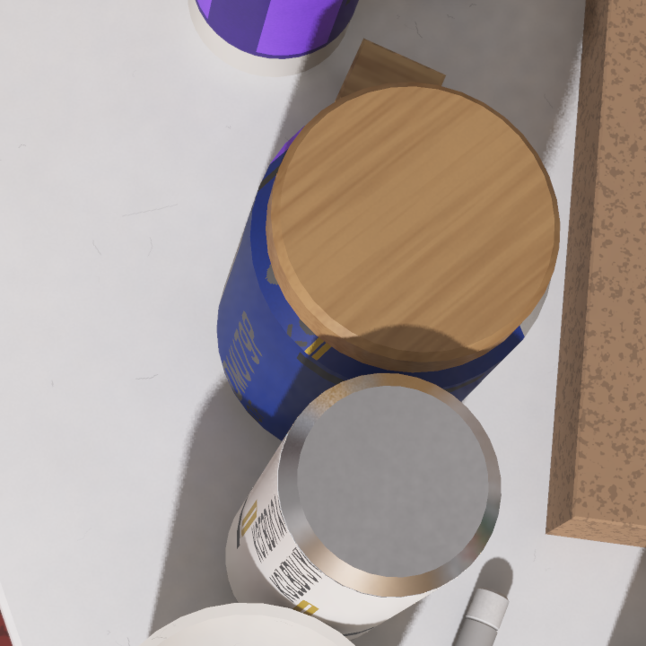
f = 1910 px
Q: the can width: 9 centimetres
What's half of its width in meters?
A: 0.045 m
